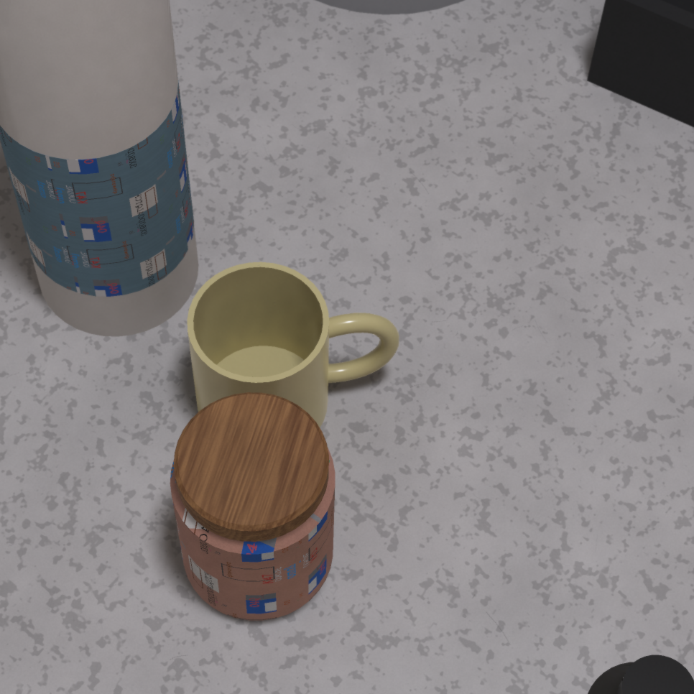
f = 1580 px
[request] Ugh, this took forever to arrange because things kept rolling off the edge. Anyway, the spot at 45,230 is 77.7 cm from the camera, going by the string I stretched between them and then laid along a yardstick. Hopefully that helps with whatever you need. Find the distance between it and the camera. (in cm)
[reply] 77.7
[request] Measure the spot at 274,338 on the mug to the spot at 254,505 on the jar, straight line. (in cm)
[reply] 16.9
